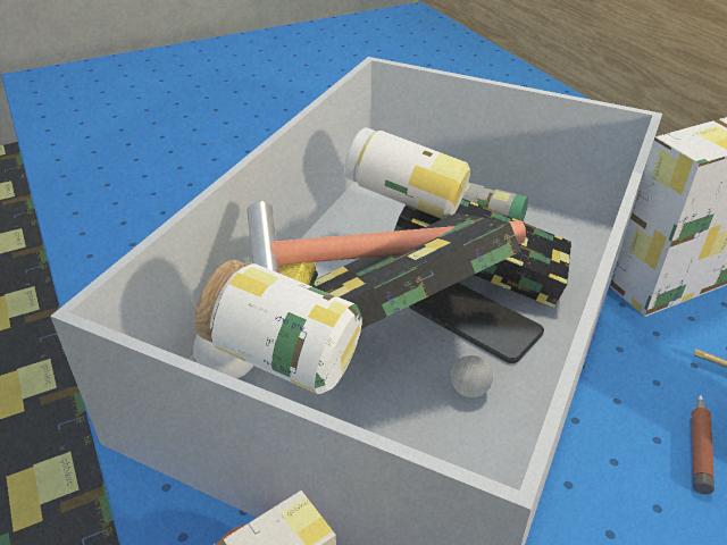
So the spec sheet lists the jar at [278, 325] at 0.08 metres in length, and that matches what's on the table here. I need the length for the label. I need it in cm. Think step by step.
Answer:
True size = 8.0 cm (as stated)
There's nothing to calculate: the length is 8.0 cm.
